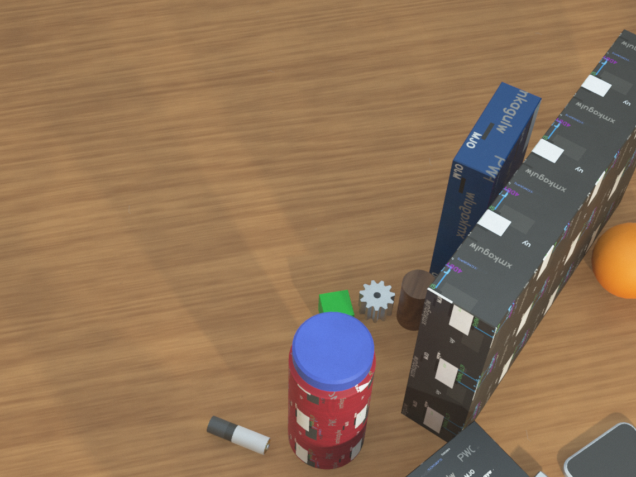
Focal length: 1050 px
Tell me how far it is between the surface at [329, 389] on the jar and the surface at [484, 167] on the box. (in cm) 20.3cm.
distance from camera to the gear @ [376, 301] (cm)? 89.7cm.
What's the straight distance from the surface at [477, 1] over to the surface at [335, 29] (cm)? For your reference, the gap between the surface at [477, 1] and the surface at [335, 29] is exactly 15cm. 15cm.
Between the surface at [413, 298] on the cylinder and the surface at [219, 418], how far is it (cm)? 17.2cm.
